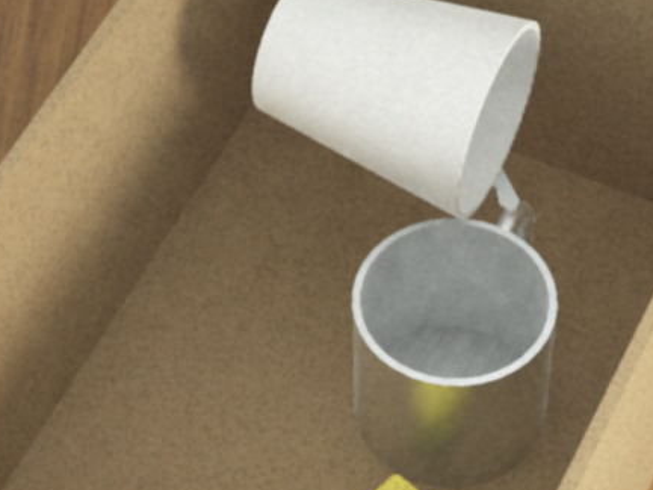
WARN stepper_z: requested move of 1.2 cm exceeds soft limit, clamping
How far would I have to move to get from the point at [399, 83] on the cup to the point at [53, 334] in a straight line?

19 cm.

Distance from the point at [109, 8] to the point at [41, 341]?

24.9 cm.

